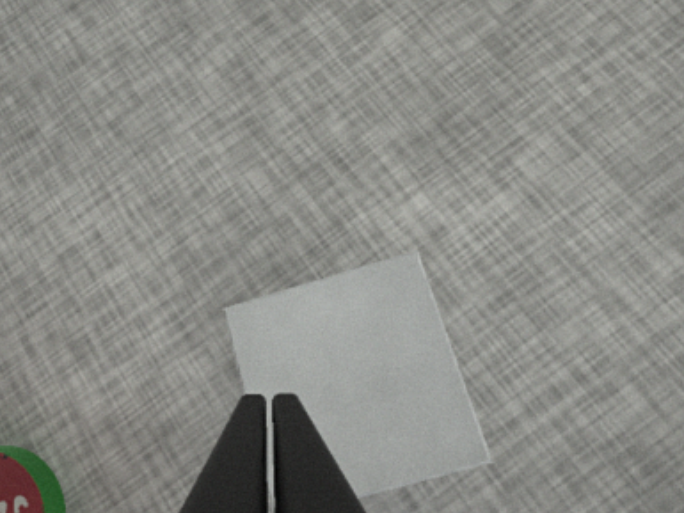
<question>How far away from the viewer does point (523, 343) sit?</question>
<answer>About 223 millimetres.</answer>
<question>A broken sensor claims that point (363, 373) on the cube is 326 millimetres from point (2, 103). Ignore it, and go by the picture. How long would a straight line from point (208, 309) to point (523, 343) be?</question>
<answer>About 128 millimetres.</answer>
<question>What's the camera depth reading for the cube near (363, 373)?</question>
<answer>About 161 millimetres.</answer>
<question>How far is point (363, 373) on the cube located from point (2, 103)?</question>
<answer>About 229 millimetres.</answer>
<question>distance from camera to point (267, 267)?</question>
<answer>About 233 millimetres.</answer>
